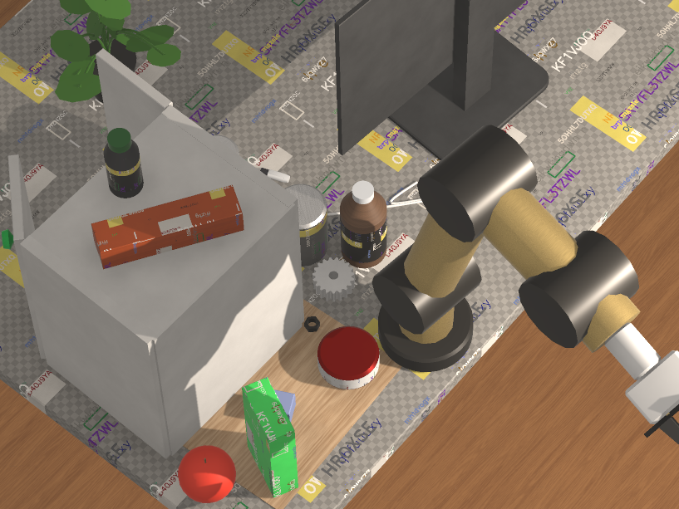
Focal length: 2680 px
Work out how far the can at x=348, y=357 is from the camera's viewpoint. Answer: 12 feet
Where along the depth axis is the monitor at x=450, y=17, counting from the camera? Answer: 12.2 feet
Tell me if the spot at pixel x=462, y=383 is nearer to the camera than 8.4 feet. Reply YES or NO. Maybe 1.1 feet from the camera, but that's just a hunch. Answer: NO
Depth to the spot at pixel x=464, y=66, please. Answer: 12.5 feet
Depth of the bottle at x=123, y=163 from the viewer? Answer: 11.1 feet
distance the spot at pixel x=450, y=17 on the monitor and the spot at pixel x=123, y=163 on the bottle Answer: 1.9 feet
